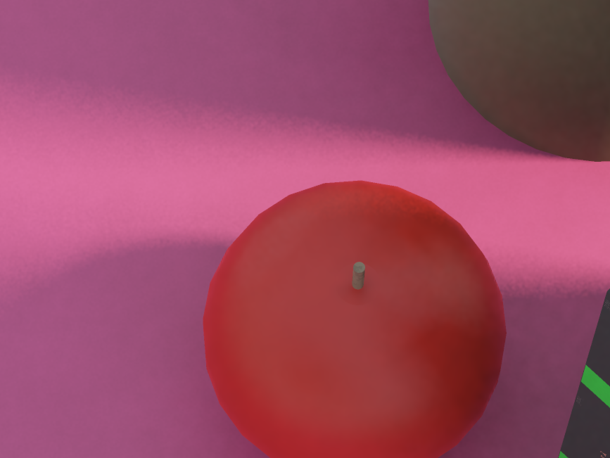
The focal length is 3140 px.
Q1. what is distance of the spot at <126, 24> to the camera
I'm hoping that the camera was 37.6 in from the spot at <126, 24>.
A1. 30.2 in

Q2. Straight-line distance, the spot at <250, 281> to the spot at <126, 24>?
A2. 4.2 in

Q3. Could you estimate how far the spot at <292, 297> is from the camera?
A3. 26.7 in

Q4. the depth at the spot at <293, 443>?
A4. 27 in

